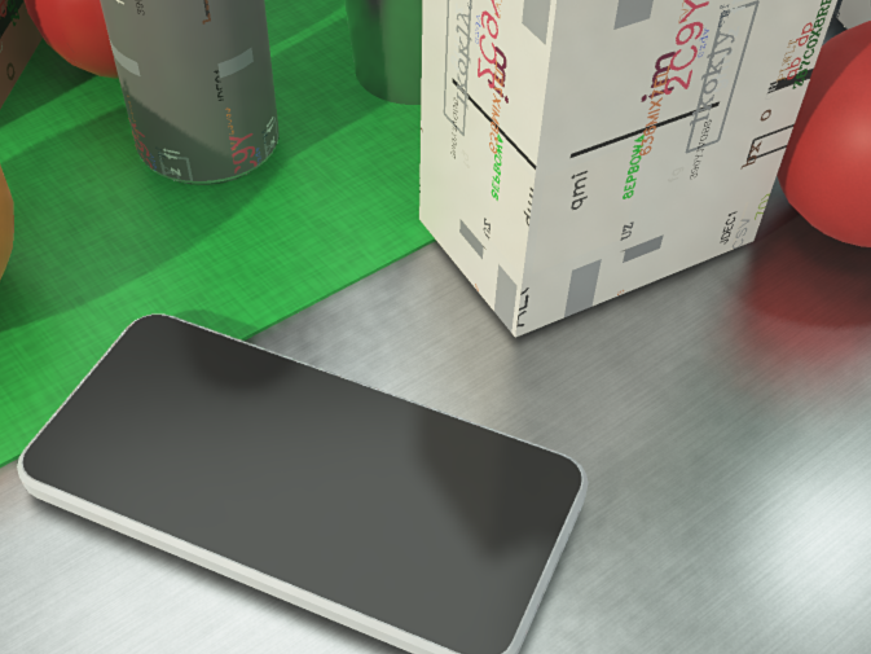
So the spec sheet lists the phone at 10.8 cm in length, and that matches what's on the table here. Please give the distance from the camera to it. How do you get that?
Real size ≈ 10.8 cm (your figure)
Opposite edges: (79, 384), (549, 578)
Apparent size = √((549 − 79)² + (578 − 384)²) = 508 px
Focal length ≈ 1060 px
Distance from the camera = focal length × real size ÷ apparent size = 1060 × 10.8 ÷ 508 = 22.5 cm
